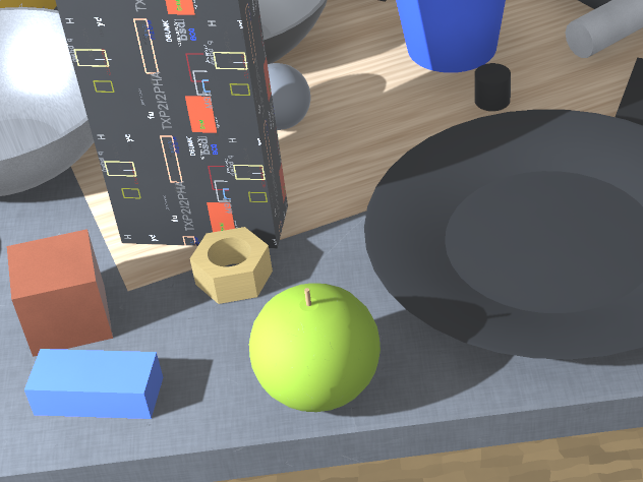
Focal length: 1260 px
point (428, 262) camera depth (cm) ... 71.2
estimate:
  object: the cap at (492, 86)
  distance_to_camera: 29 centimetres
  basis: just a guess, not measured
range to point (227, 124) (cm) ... 68.8
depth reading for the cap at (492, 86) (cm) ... 81.5
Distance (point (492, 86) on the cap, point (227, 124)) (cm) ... 20.9
